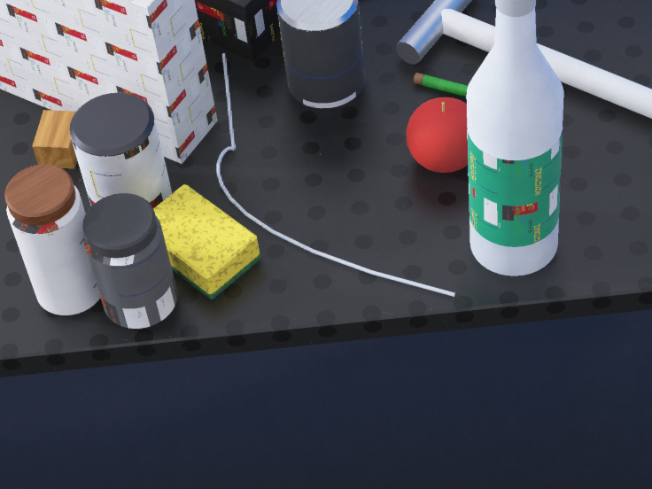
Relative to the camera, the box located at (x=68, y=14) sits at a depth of 1.5 m.
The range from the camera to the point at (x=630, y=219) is 1.5 m.
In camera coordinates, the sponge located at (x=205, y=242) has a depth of 1.48 m.
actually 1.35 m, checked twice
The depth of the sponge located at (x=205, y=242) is 1.35 m.
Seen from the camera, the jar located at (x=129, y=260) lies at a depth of 1.27 m.
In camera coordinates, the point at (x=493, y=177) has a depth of 1.26 m.
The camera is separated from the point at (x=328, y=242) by 1.38 m.
